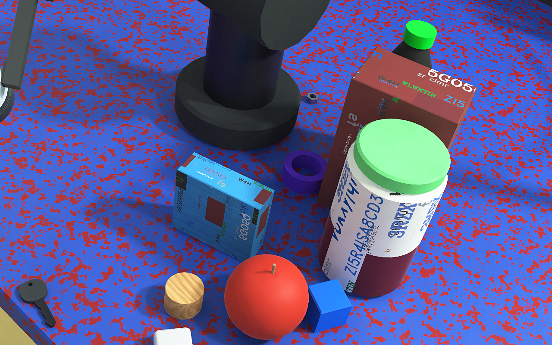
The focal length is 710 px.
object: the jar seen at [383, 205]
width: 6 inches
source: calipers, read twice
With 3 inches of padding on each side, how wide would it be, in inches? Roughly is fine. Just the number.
12
